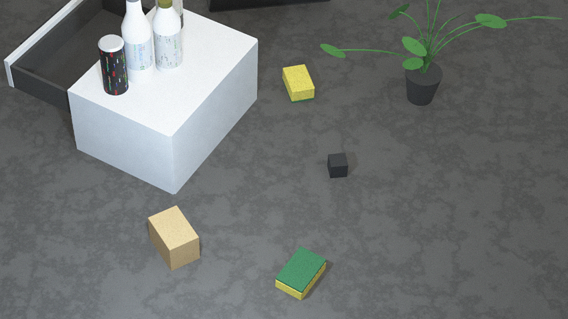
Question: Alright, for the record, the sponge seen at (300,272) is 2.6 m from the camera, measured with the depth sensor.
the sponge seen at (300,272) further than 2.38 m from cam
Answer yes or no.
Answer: yes

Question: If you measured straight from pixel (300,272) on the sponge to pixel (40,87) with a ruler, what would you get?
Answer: Straight line: 0.86 m.

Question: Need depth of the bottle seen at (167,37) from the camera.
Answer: The depth is 2.69 m.

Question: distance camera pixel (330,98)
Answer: That's 3.06 m.

